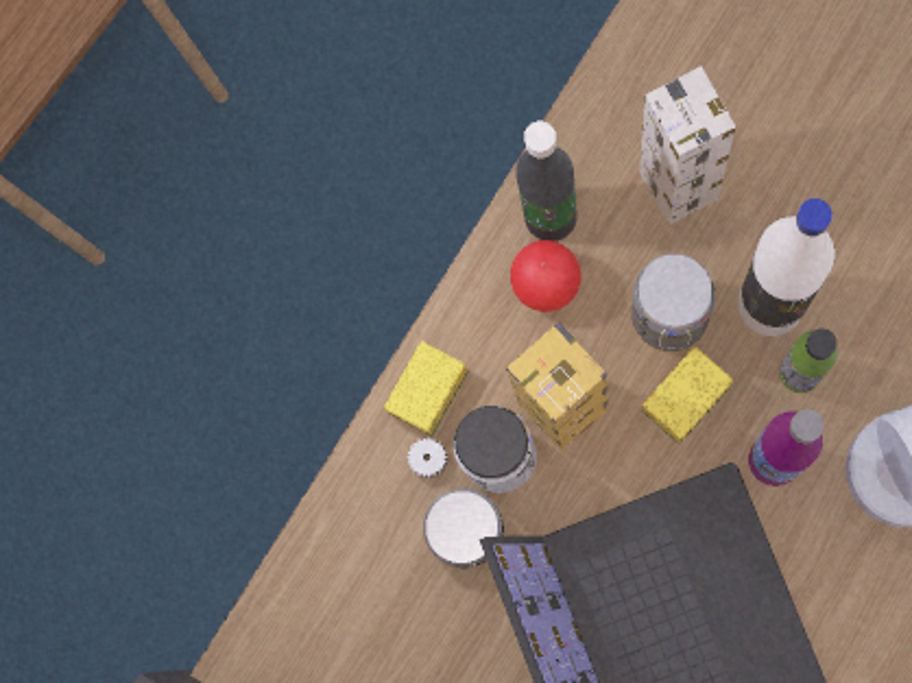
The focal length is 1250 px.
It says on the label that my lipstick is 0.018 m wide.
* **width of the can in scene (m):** 0.08
